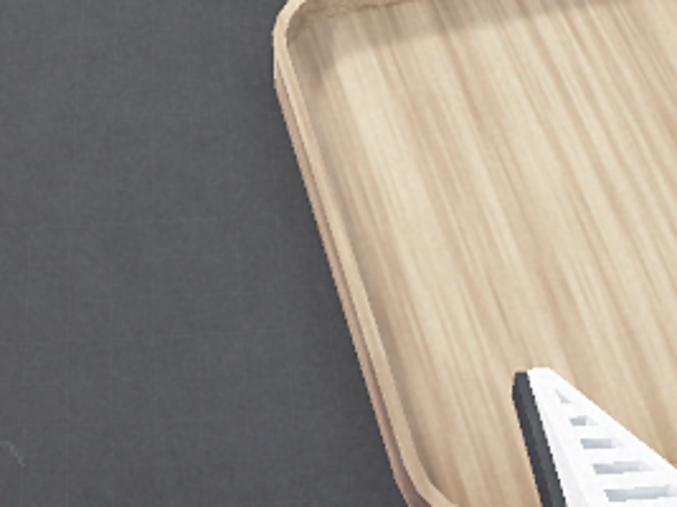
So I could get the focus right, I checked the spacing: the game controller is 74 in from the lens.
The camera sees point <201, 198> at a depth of 9 in.
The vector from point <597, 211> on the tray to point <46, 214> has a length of 5 in.
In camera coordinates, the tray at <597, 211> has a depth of 9 in.
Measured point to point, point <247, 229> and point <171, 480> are 2 in apart.
